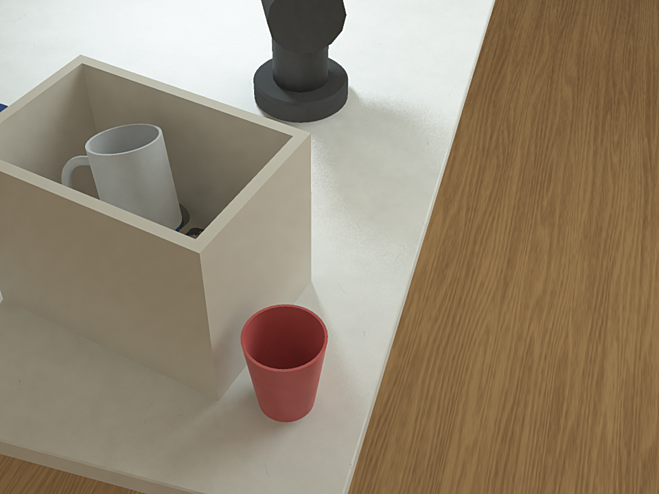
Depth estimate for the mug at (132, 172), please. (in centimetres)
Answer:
89.5
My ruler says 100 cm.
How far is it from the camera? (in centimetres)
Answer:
100
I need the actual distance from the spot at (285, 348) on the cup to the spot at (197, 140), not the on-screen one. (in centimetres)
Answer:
28.1
